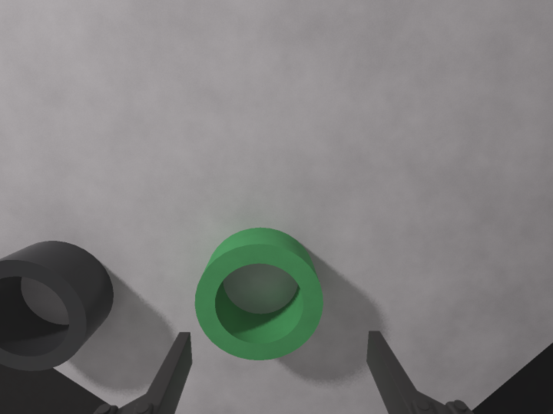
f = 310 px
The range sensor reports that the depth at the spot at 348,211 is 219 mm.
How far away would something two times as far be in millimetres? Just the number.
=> 438
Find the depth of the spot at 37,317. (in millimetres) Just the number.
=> 229
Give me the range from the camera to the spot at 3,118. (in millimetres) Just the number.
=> 200
